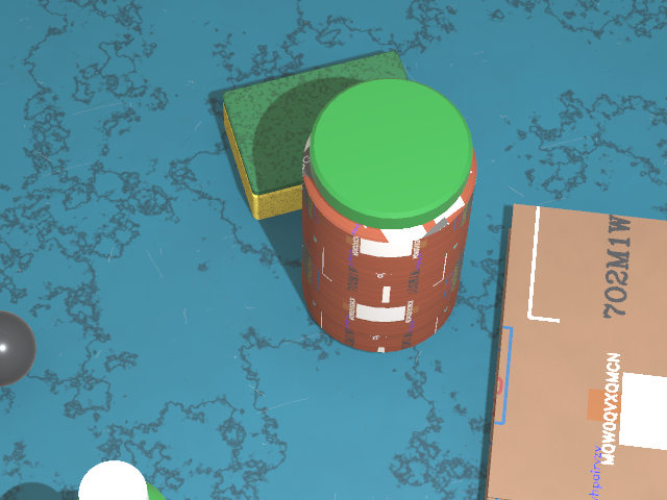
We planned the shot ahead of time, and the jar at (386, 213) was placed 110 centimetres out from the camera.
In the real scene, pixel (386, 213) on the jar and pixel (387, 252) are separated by 3.6 centimetres, point to point.
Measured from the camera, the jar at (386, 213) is 110 centimetres away.
